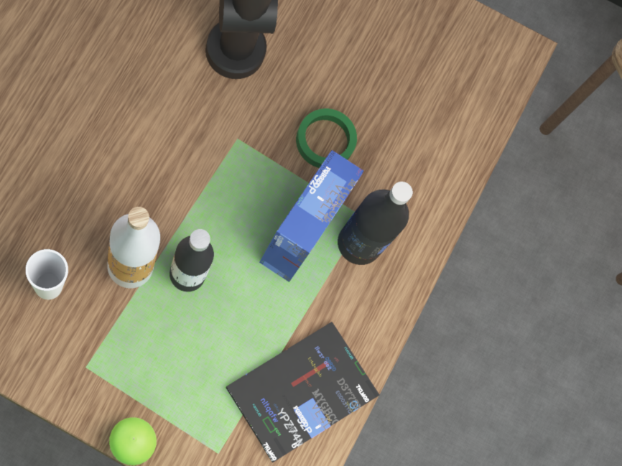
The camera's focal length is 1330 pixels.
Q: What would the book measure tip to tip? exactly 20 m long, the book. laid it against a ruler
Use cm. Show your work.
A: 20 m can't be right, so I'll go by the picture.
Distance from the camera ~ 213.8 cm
Opposite edges: (249, 424), (354, 358)
Size in pixels = sqrt((354 - 249)**2 + (424 - 358)**2) = 124 px
Actual size = distance from the camera * size in pixels / focal length = 213.8 * 124 / 1330 = 19.9 cm
